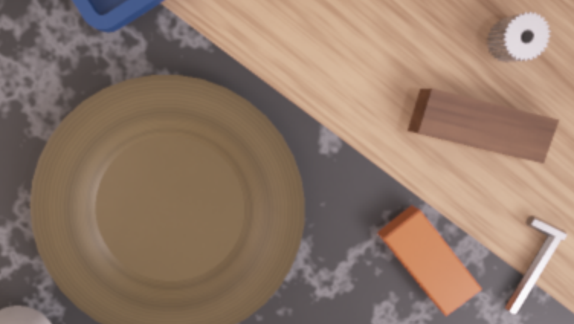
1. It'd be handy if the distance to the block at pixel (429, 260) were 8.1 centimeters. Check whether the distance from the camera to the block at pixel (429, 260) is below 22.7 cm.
No
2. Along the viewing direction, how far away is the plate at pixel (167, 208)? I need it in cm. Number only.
30.6
